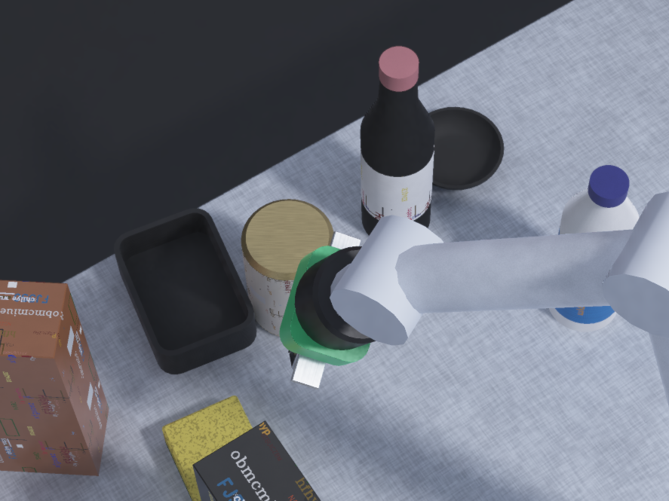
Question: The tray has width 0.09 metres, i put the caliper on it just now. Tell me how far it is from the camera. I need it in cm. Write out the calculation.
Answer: True span ≈ 9.0 cm, as given
Edges: (135, 311), (235, 269)
Span in pixels = sqrt((235 - 135)^2 + (311 - 269)^2) = 108 px
Focal length ≈ 1680 px
Depth = focal length * true span / span in pixels = 1680 * 9.0 / 108 = 140.0 cm
